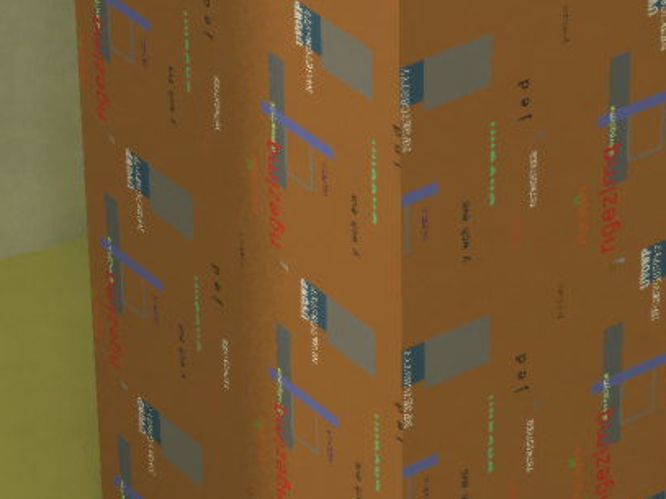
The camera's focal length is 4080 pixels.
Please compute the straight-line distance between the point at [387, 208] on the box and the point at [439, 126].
approx. 0.017 meters
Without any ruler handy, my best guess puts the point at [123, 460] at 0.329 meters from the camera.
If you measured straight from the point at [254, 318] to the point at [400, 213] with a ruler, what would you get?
approx. 0.06 meters
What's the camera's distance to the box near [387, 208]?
approx. 0.654 meters
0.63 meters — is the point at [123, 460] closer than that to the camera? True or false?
false
